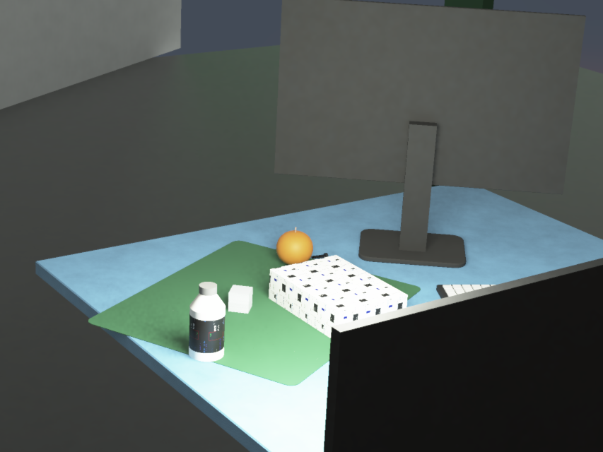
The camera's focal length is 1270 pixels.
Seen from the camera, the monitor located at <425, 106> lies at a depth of 2.55 m.
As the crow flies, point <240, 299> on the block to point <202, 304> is 0.22 m.
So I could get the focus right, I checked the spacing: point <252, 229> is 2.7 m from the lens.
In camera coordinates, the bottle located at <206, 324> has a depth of 2.08 m.
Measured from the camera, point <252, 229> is 2.7 m away.
